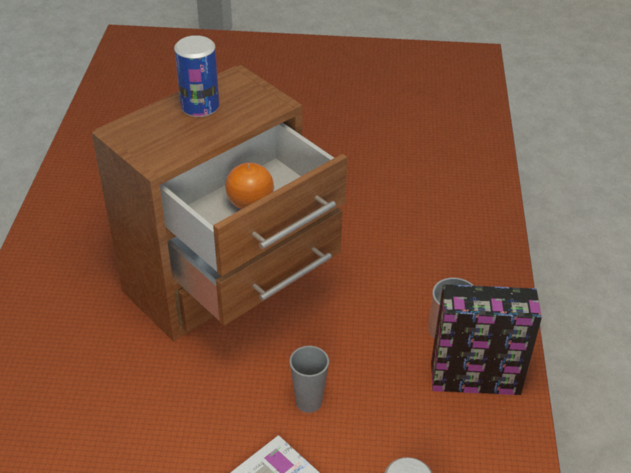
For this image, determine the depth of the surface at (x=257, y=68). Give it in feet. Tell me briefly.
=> The surface at (x=257, y=68) is at a depth of 7.7 feet.
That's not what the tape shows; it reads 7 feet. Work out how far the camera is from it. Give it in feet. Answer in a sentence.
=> The range from the camera to the surface at (x=257, y=68) is 7 feet.
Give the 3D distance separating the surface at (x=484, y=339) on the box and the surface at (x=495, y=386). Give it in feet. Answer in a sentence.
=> The direct distance between the surface at (x=484, y=339) on the box and the surface at (x=495, y=386) works out to 0.4 feet.
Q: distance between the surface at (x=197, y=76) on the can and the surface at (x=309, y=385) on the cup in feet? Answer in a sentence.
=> The surface at (x=197, y=76) on the can and the surface at (x=309, y=385) on the cup are 1.6 feet apart.
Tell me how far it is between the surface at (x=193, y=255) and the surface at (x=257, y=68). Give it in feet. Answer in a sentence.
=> The direct distance between the surface at (x=193, y=255) and the surface at (x=257, y=68) works out to 2.6 feet.
